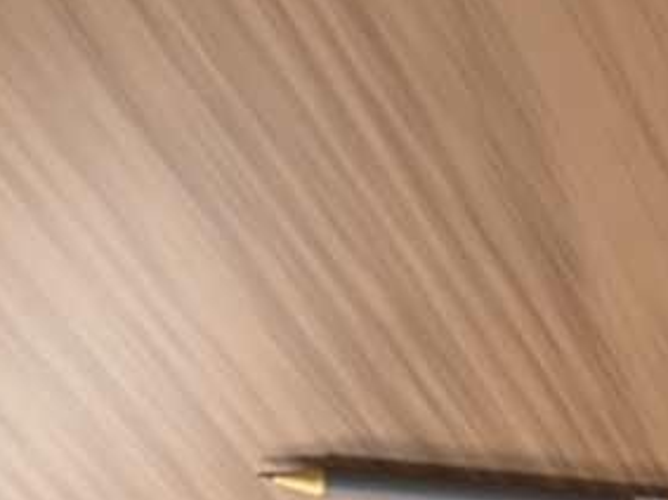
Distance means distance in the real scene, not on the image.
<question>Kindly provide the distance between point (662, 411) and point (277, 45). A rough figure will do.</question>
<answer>About 7 inches.</answer>
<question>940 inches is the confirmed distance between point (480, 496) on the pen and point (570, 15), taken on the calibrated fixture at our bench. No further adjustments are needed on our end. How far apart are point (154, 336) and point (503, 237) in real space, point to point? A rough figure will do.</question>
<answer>That's roughly 4 inches.</answer>
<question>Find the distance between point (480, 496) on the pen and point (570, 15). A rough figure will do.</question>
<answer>About 6 inches, going by the photo. Is 940 inches a typo?</answer>
